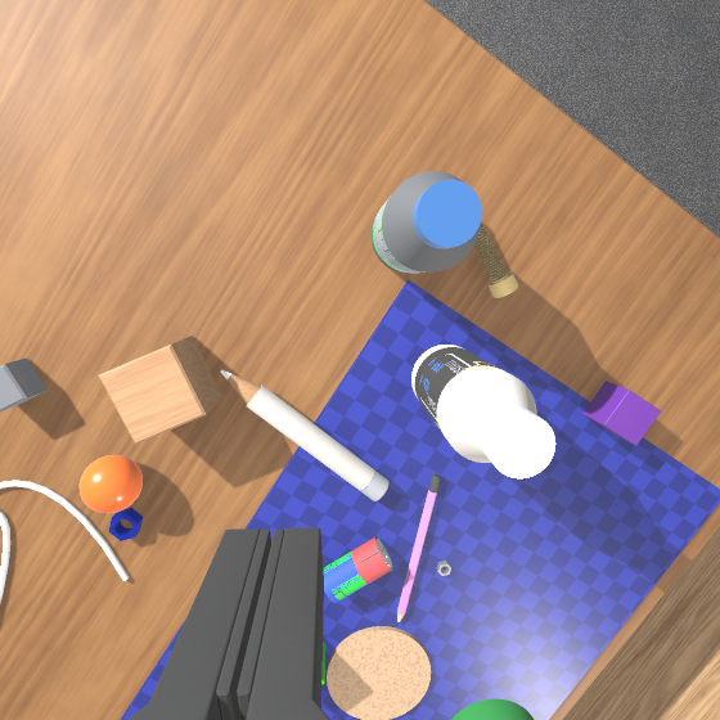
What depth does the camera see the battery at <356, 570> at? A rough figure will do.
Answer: 0.35 metres
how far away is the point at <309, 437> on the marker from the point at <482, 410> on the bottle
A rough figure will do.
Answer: 0.14 metres
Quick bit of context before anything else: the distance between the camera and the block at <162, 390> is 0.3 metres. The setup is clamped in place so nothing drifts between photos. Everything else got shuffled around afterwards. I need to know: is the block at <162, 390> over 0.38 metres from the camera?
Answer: no
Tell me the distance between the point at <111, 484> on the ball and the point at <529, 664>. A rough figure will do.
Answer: 0.36 metres
